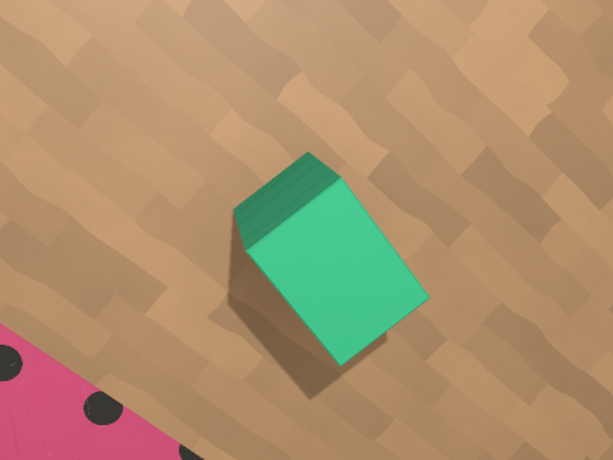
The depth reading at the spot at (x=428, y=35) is 40.1 centimetres.
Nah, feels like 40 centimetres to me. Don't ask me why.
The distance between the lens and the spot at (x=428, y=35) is 40.1 centimetres.
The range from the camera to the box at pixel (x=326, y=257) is 31.9 centimetres.
